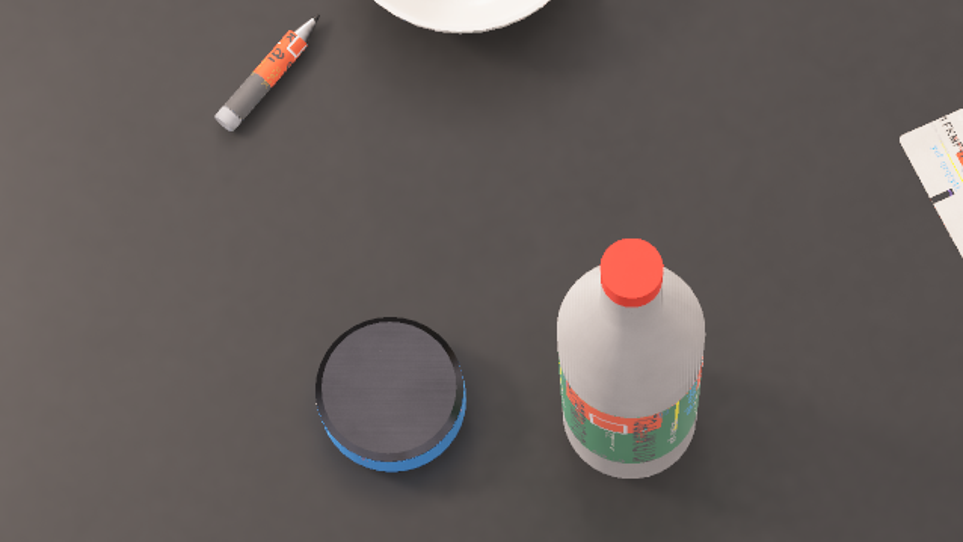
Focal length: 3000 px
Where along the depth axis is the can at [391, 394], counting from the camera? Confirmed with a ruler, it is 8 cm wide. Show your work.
Actual size ~ 8.0 cm, as given
Opposite edges: (318, 412), (462, 376)
Size in pixels = sqrt((462 - 318)**2 + (412 - 376)**2) = 148 px
Depth = focal length * actual size / size in pixels = 3000 * 8.0 / 148 = 162.2 cm
